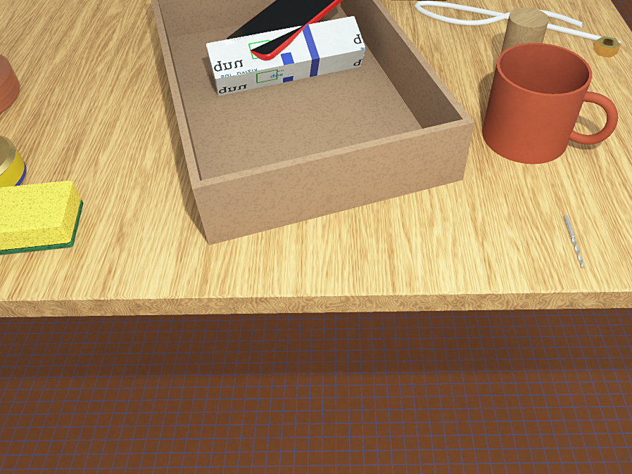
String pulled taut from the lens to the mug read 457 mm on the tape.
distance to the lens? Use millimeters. 457 mm
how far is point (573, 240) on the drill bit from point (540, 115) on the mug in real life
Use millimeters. 102 mm
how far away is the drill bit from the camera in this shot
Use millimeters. 434 mm
